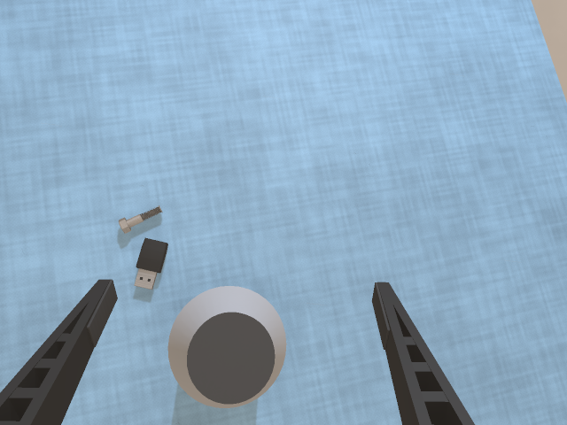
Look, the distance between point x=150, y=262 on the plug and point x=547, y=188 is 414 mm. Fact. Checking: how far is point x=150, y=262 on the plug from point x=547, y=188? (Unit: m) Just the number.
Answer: 0.414
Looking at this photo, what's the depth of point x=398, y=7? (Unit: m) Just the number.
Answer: 0.483
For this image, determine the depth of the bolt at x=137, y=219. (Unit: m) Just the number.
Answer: 0.383
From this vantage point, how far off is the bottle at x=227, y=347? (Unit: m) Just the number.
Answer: 0.19
